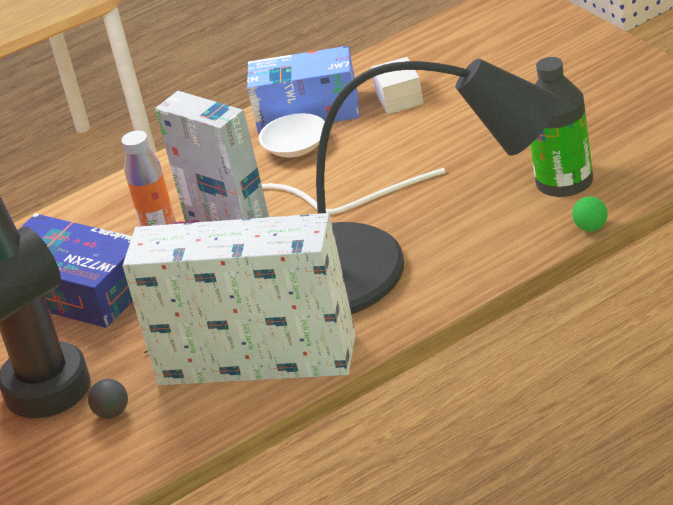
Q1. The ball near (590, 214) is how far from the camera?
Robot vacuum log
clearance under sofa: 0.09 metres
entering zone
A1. approx. 2.31 metres

